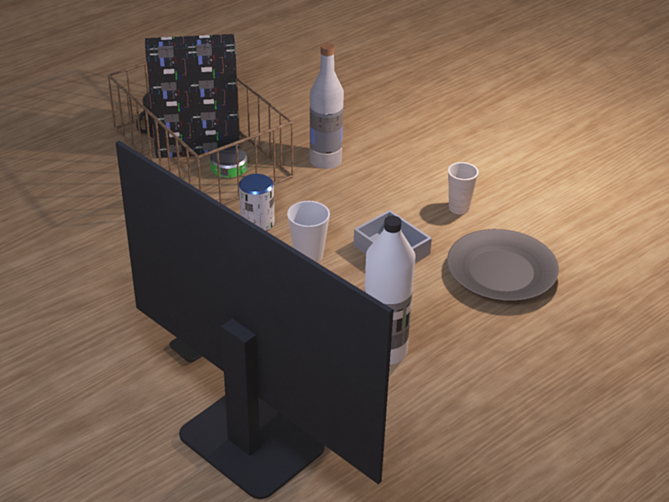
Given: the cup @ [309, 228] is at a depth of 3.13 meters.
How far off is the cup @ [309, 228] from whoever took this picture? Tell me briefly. Along the camera's viewing axis, the cup @ [309, 228] is 3.13 meters out.
